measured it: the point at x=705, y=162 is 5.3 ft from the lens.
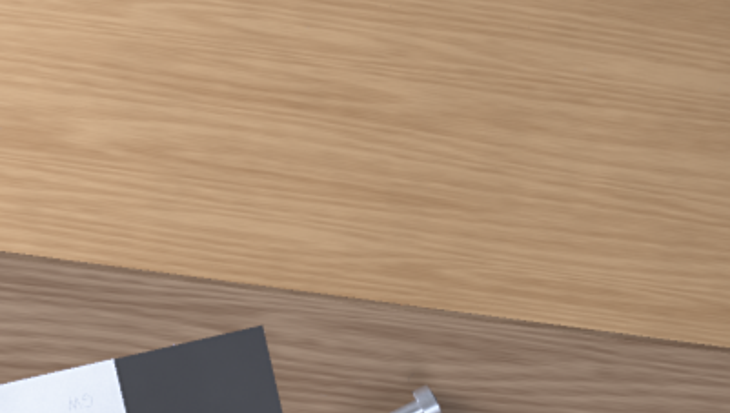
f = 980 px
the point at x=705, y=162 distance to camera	5.3 ft.
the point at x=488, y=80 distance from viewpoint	5.2 ft.
